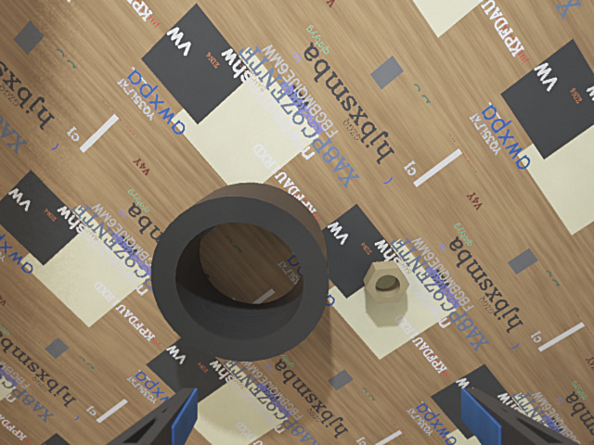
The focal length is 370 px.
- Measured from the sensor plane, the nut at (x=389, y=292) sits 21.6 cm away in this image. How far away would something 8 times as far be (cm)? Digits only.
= 172.8
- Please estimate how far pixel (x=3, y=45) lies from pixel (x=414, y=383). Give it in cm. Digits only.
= 30.4
